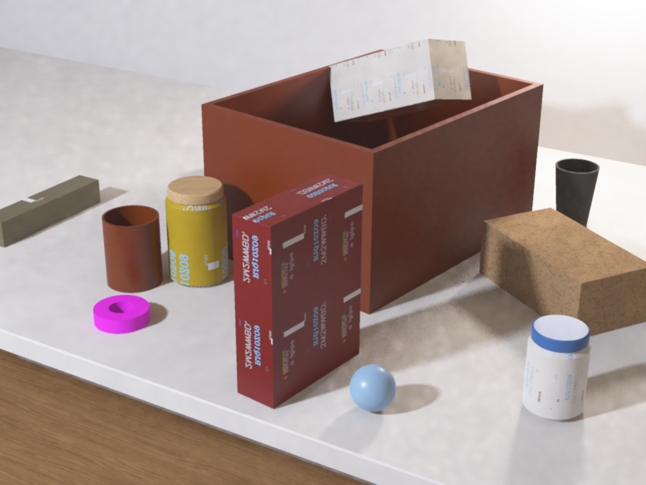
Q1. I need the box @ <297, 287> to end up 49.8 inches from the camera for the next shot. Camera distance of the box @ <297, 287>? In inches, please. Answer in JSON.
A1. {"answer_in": 47.5}

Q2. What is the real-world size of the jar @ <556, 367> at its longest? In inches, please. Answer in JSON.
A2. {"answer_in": 4.5}

